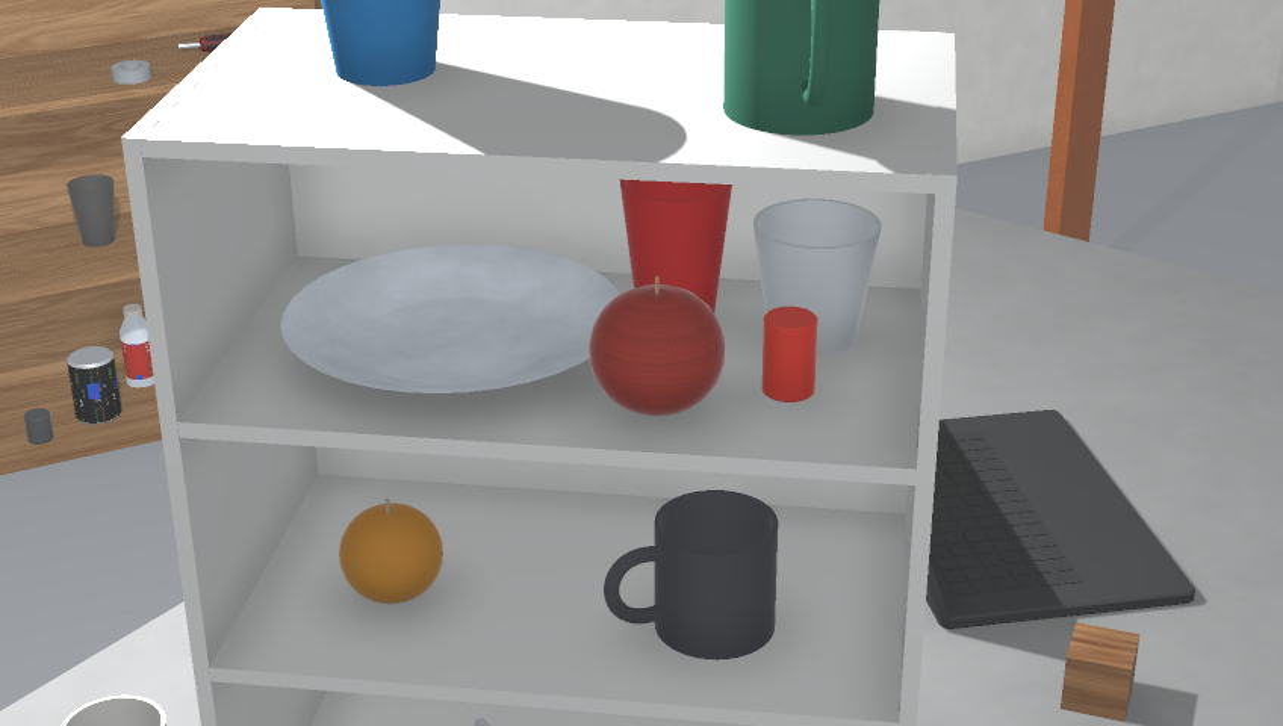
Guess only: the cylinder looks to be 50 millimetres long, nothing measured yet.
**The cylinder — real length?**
about 56 millimetres

